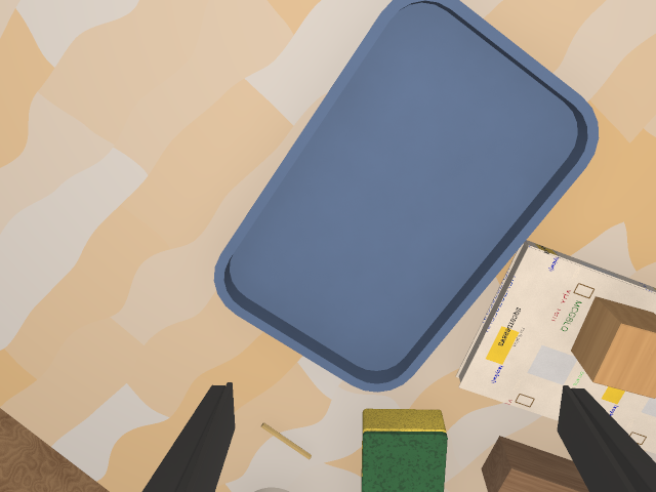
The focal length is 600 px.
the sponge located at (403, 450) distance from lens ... 18.4 in.
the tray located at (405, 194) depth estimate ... 17.2 in.
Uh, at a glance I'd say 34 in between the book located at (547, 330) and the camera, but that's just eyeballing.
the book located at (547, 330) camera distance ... 17.7 in.
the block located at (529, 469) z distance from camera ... 18.5 in.
